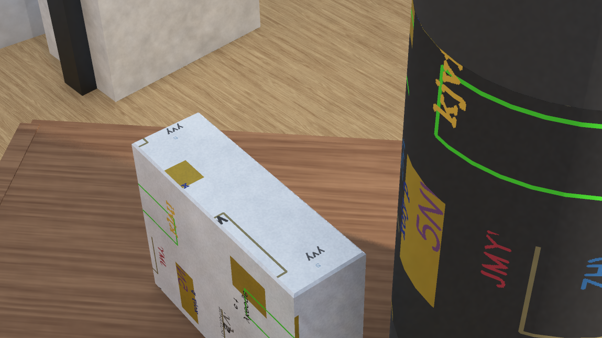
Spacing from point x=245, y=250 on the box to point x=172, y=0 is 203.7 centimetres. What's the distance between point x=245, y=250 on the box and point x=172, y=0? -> 203.7 centimetres
